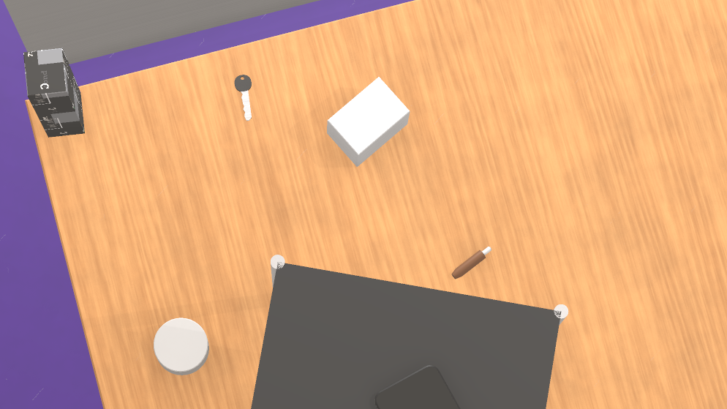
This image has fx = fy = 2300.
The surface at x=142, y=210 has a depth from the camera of 8.3 ft.
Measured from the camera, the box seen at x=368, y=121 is 8.1 ft away.
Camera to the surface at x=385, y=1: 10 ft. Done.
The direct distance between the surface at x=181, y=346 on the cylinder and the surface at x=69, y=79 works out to 1 ft.
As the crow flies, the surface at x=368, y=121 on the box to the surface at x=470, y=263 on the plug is 0.6 ft.
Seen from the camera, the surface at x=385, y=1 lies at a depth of 10 ft.
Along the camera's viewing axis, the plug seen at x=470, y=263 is 7.8 ft out.
